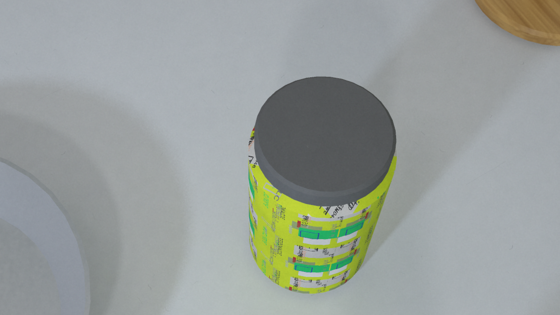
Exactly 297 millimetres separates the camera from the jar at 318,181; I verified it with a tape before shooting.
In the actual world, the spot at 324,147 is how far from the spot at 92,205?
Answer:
172 millimetres
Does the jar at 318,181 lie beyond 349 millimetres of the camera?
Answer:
No
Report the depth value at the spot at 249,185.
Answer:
341 millimetres
